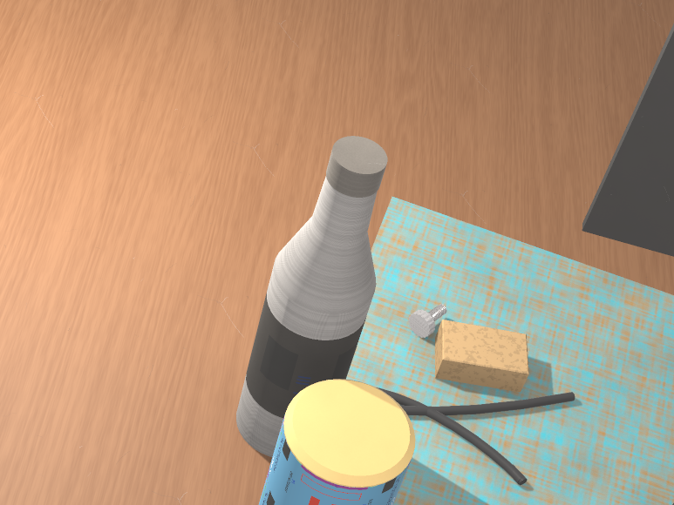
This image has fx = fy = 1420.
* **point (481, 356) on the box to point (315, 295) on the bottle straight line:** 20.5 cm
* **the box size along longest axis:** 6.4 cm
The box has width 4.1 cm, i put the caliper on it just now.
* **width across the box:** 4.1 cm
